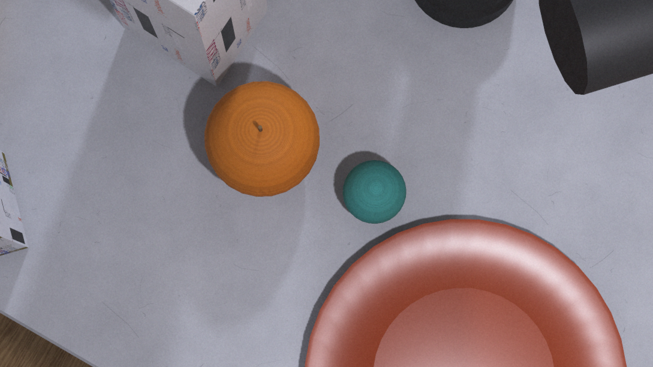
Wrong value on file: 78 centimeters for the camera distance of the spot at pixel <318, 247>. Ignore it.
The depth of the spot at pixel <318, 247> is 90.9 centimeters.
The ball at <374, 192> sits 87.2 centimeters from the camera.
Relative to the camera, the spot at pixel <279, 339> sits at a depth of 90.1 centimeters.
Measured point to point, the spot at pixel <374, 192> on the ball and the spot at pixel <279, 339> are 12.2 centimeters apart.
